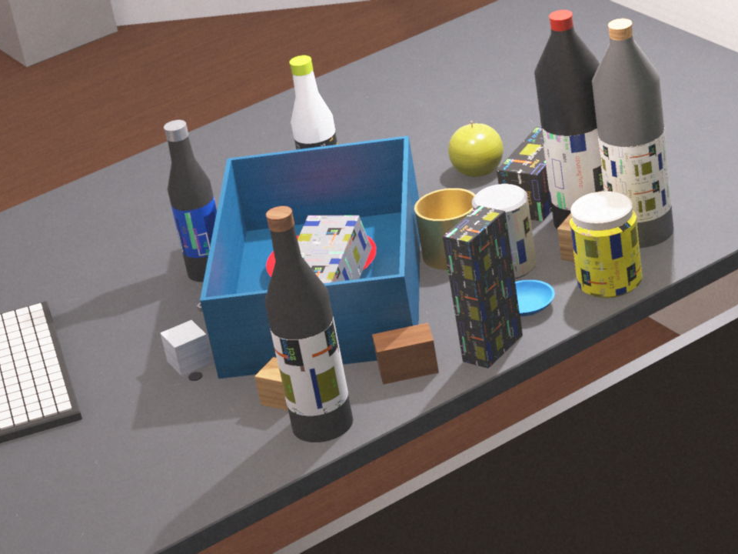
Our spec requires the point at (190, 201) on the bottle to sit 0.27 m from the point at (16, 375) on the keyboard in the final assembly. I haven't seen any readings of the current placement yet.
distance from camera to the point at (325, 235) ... 2.75 m.
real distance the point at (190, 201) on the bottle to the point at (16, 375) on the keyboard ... 0.33 m.
